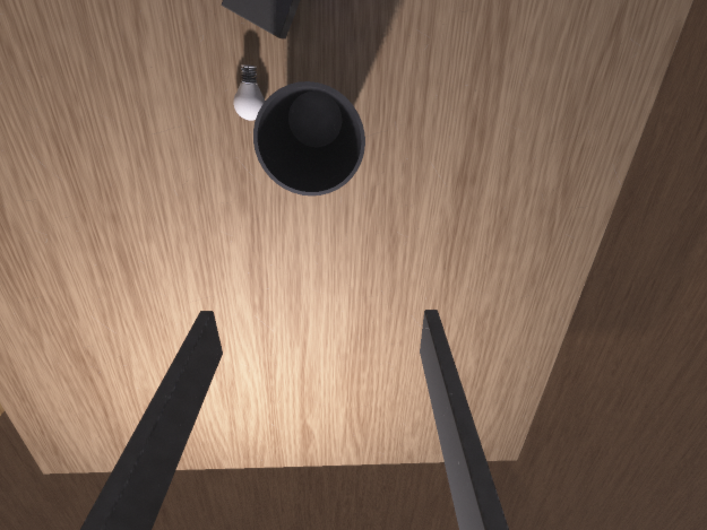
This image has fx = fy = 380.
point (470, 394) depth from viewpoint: 56.4 cm
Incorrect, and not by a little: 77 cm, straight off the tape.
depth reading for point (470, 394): 77 cm
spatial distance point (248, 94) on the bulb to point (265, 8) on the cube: 9.3 cm
